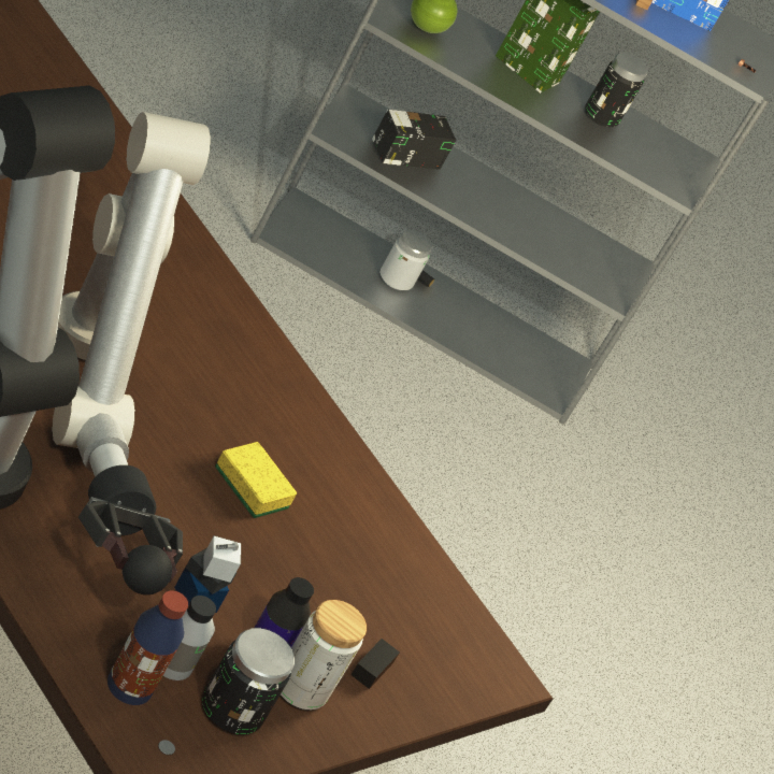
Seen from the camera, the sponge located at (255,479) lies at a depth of 3.5 meters.
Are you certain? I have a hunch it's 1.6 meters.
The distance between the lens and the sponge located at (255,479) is 3.5 meters.
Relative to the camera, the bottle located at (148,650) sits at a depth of 3.2 meters.
